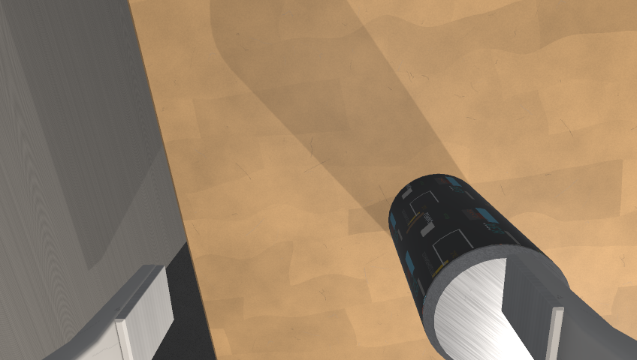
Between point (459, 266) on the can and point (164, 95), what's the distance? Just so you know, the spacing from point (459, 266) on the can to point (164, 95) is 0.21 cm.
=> It looks closer to 0.214 m, so I'd double-check that 0.21 cm.
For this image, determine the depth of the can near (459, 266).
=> 0.182 m.
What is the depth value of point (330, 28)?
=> 0.27 m.
